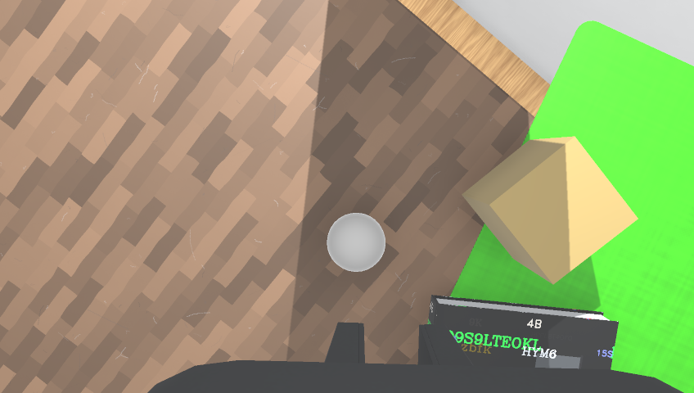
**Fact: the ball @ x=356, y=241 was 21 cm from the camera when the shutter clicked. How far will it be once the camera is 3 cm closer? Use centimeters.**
Going by the figure you gave, it's 18 cm.

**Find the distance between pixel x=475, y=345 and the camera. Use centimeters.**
23.1 cm.

